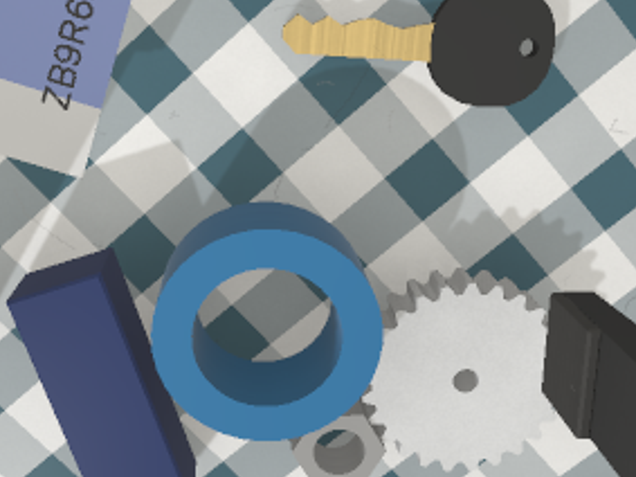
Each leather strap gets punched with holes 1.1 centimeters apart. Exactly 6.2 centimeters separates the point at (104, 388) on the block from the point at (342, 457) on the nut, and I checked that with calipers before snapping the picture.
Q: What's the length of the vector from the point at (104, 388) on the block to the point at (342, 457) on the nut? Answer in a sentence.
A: The point at (104, 388) on the block and the point at (342, 457) on the nut are 6.2 centimeters apart.
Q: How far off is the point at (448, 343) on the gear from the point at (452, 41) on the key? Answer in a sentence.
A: The direct distance between the point at (452, 41) on the key and the point at (448, 343) on the gear works out to 6.7 centimeters.
